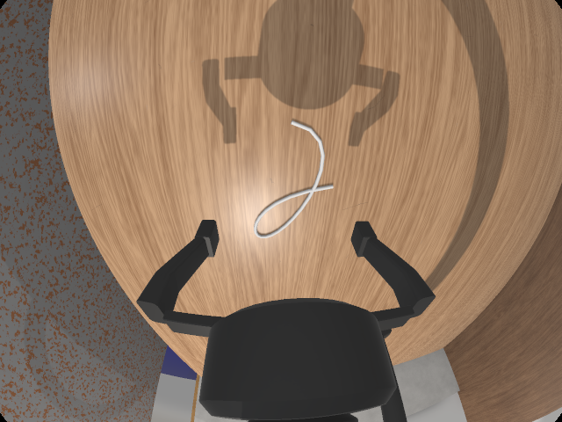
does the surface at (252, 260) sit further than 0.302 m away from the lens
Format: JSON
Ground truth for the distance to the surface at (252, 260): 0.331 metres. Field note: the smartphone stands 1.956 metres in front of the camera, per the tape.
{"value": true}
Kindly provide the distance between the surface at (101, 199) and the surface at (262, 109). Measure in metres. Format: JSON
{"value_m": 0.286}
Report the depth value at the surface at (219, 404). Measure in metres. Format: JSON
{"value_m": 0.051}
